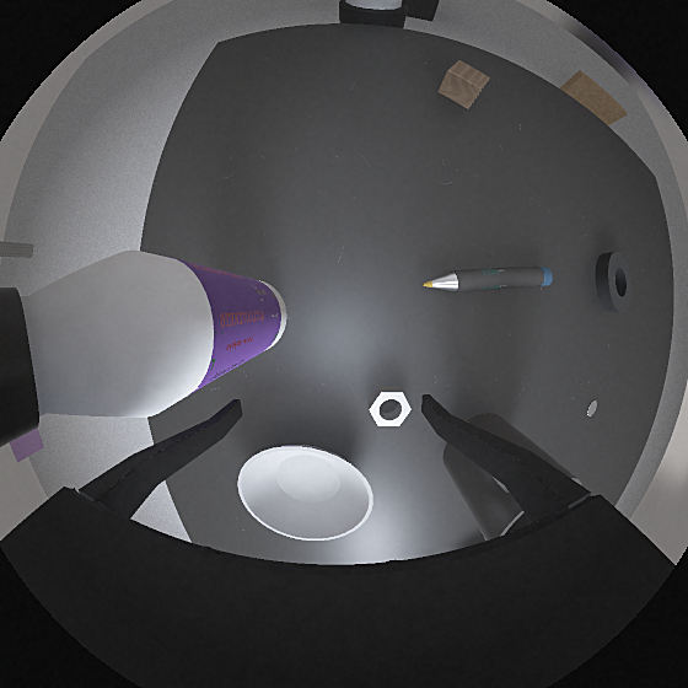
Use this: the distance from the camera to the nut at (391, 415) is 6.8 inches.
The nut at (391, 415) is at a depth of 6.8 inches.
